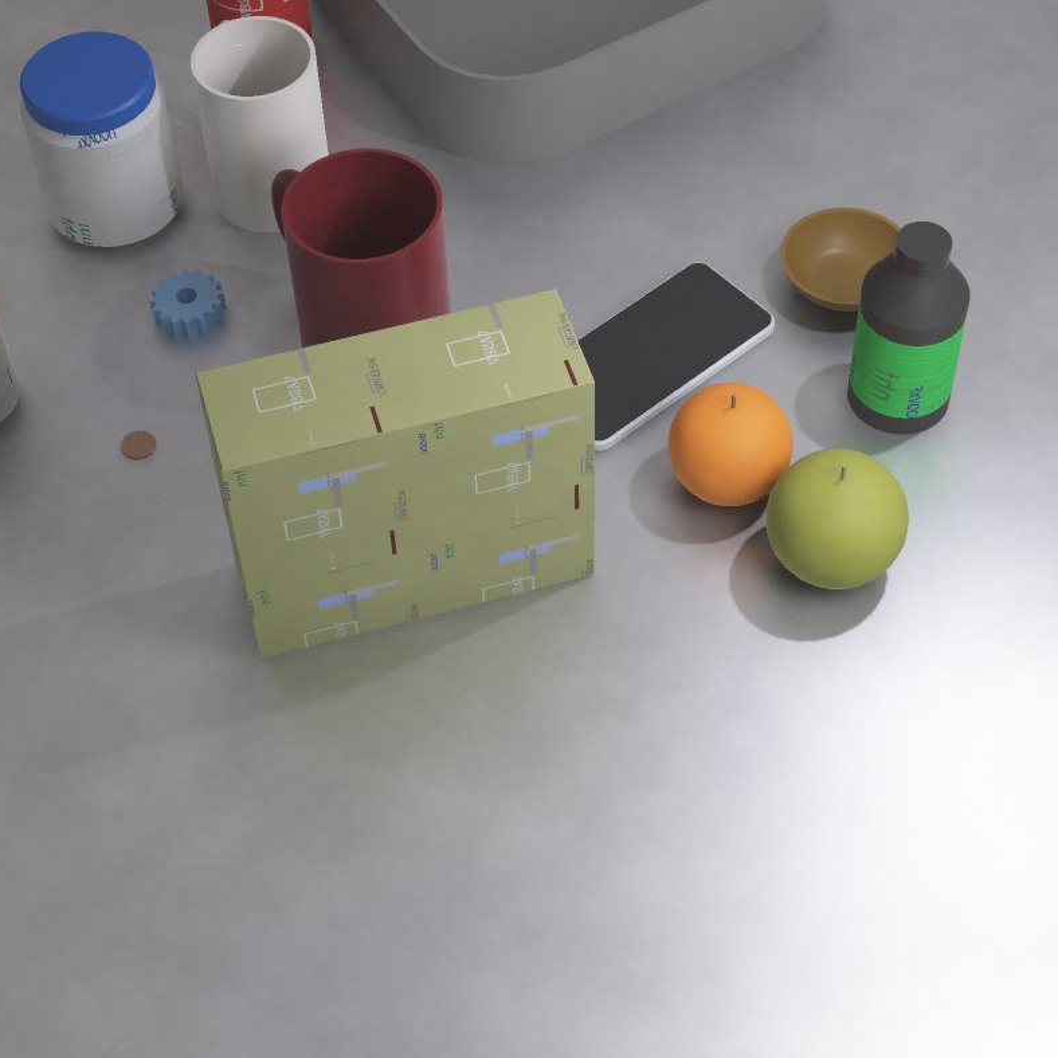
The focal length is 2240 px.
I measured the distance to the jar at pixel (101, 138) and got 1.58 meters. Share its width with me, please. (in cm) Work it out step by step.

Distance from the camera = 158.0 cm (from the question)
Edge pixels: (33, 156), (168, 122)
Apparent size = sqrt((168 - 33)^2 + (156 - 122)^2) = 139 px
True size = distance from the camera * apparent size / focal length = 158.0 * 139 / 2240 = 9.8 cm
